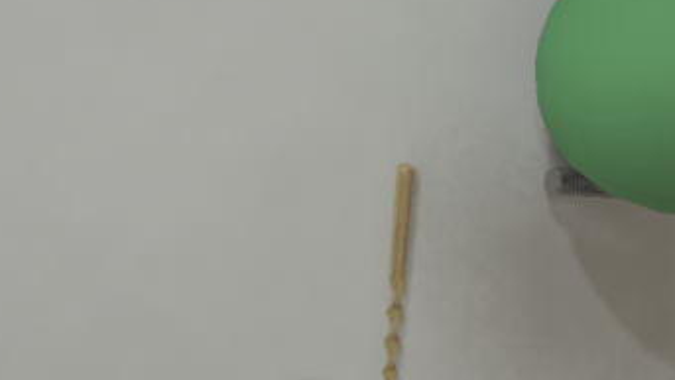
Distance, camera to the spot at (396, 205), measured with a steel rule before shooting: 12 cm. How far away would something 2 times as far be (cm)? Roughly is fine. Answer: 24 cm
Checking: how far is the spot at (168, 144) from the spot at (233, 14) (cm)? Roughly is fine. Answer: 2 cm
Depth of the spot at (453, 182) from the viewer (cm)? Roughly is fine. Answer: 12 cm
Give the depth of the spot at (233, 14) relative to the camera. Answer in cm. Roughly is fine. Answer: 10 cm
